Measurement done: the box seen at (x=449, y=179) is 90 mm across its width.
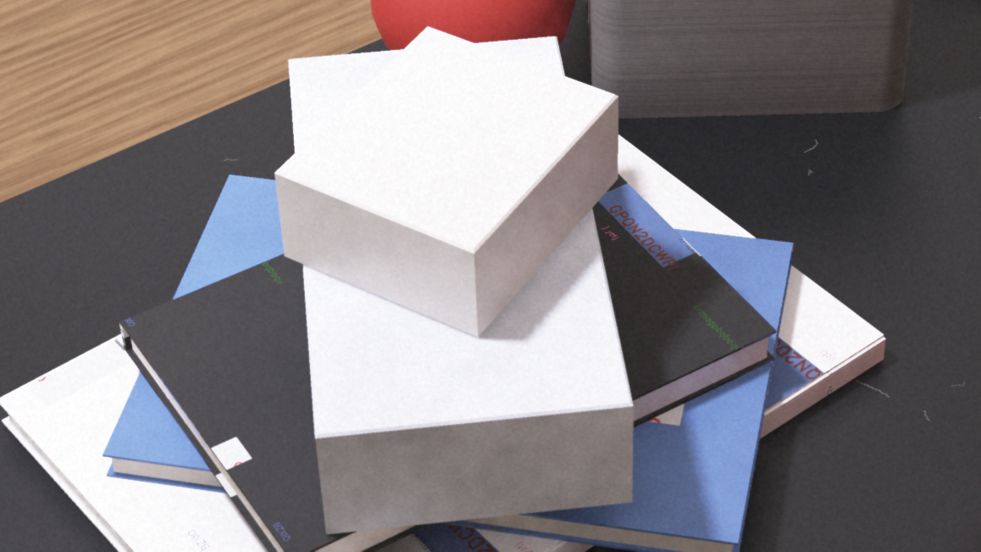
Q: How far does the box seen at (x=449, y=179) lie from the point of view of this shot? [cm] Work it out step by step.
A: Physical span = 9.0 cm (your figure)
Opposite edges: (326, 123), (573, 227)
Span in pixels = sqrt((573 - 326)^2 + (227 - 123)^2) = 268 px
Focal length ≈ 2420 px
Depth = focal length * physical span / span in pixels = 2420 * 9.0 / 268 = 81.3 cm
